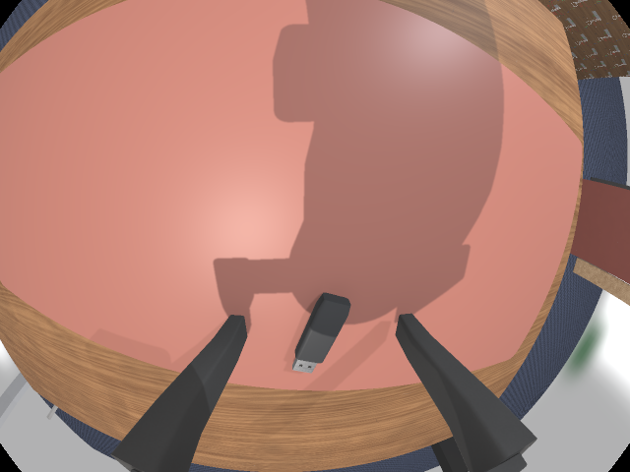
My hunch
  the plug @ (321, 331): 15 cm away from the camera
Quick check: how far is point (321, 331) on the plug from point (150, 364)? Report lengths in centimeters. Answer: 13.3
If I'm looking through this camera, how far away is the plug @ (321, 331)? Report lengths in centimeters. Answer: 11.1
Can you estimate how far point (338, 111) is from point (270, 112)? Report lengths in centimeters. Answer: 2.9
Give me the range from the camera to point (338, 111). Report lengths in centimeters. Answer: 9
